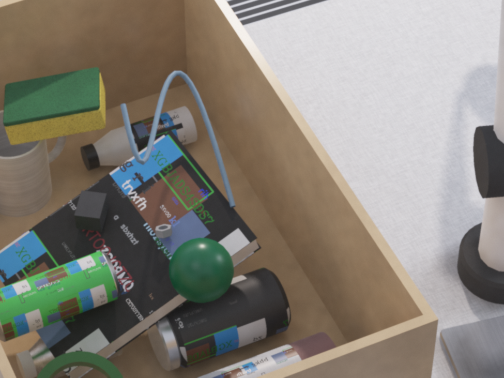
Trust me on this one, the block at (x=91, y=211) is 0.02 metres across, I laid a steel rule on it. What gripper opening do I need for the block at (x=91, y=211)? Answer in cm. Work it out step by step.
Actual span = 2.0 cm (from the question)
No estimate is needed, so the answer is 2.0 cm.
